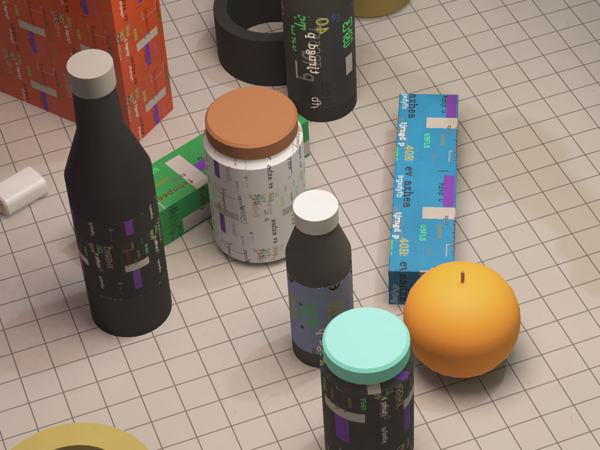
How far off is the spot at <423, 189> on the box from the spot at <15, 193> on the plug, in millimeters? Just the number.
317
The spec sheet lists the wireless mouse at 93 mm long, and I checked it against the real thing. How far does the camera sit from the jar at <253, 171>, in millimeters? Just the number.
1226
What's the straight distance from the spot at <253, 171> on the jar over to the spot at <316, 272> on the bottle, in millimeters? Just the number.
109
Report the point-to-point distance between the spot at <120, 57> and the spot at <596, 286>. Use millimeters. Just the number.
402
